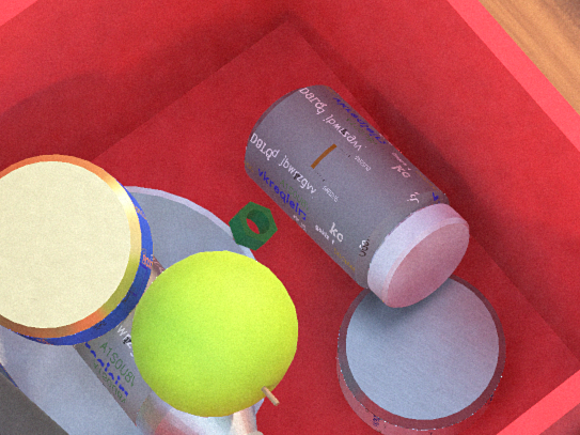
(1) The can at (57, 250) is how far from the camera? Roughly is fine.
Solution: Approx. 1.1 m.
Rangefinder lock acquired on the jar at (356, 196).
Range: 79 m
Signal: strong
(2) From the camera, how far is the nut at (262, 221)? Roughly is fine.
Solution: Approx. 1.18 m.
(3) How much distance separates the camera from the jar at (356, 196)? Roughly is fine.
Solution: 79 m can't be right. It looks like about 1.18 m.
